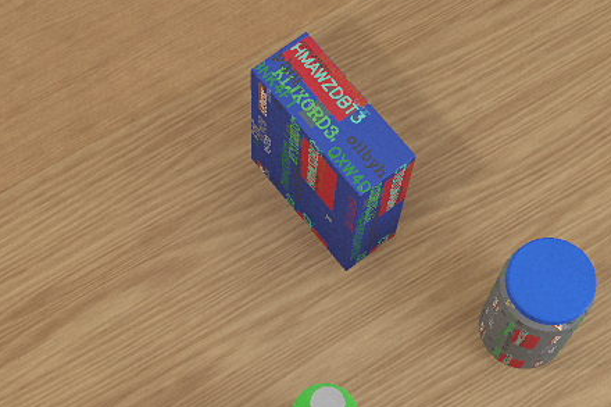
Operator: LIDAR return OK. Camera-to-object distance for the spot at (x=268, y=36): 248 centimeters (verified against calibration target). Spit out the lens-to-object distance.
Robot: 248 centimeters, as you mentioned.
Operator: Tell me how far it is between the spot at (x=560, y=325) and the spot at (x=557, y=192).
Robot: It comes to 23 centimeters.
